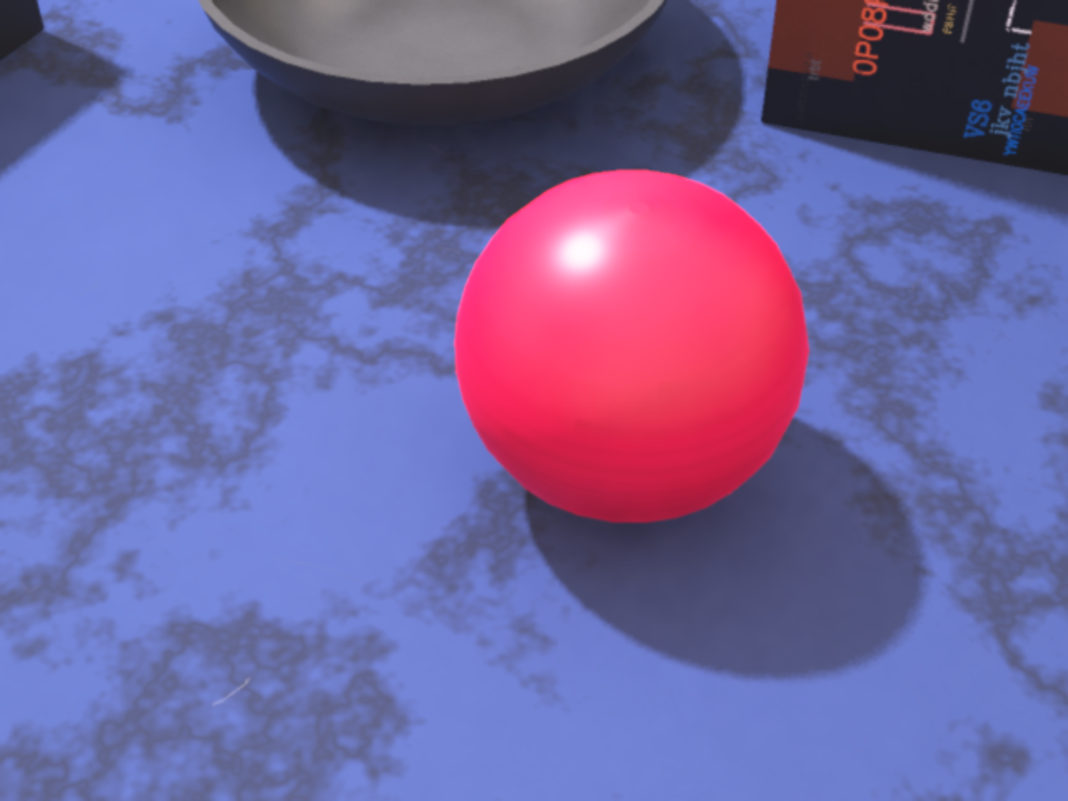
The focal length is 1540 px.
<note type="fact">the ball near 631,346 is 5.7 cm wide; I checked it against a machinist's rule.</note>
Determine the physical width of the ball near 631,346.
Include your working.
True size = 5.7 cm (your figure)
There's nothing to calculate: the width is 5.7 cm.
